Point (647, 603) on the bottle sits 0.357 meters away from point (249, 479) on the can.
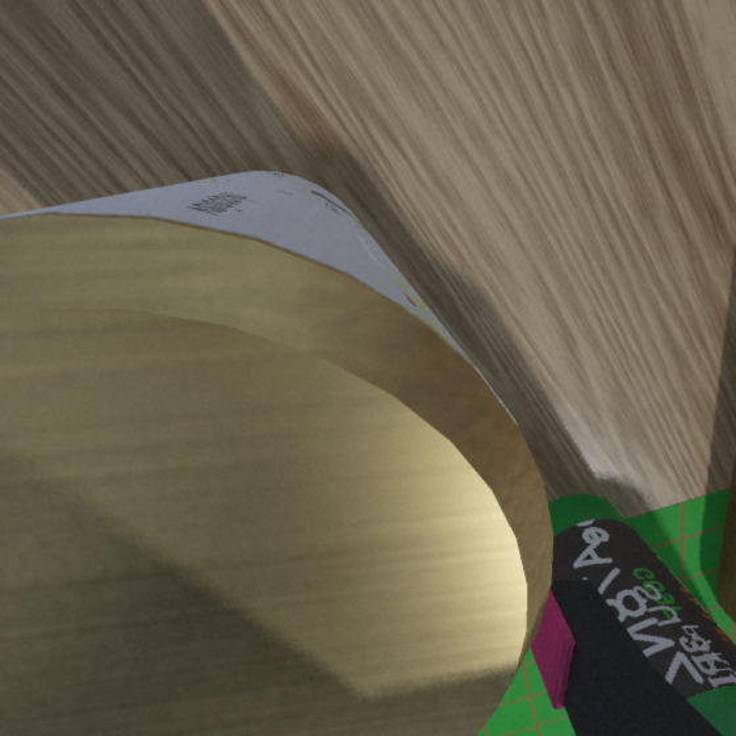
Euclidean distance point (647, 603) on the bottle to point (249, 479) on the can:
0.357 meters.
